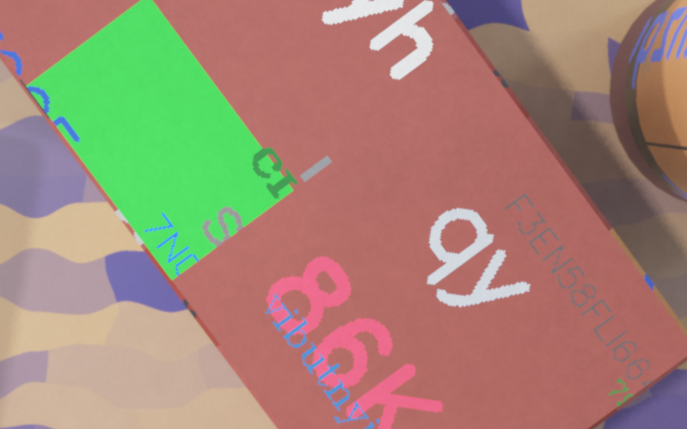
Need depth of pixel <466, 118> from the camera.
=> ~23.4 centimeters.
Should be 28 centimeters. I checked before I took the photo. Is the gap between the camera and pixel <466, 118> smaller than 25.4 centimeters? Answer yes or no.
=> No.
